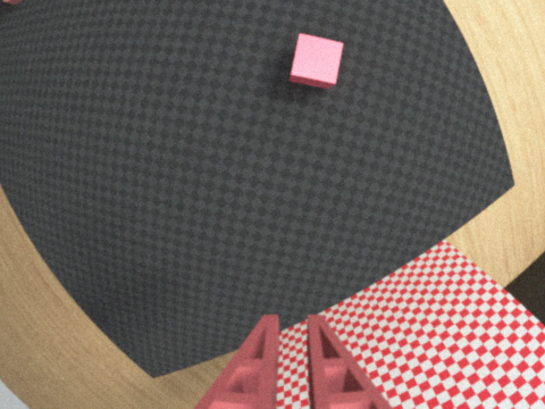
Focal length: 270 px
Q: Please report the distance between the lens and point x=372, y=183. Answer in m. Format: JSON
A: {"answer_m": 0.246}
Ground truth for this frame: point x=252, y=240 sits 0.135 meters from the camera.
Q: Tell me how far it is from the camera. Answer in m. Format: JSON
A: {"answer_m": 0.135}
